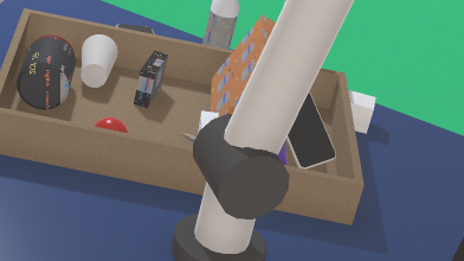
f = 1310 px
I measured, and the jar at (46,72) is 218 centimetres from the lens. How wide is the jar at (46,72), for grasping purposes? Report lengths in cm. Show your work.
Distance from the camera = 218.0 cm (as stated)
Edges: (22, 65), (71, 79)
Apparent size = √((71 - 22)² + (79 - 65)²) = 51 px
Physical size = distance from the camera · apparent size / focal length = 218.0 · 51 / 1310 = 8.5 cm
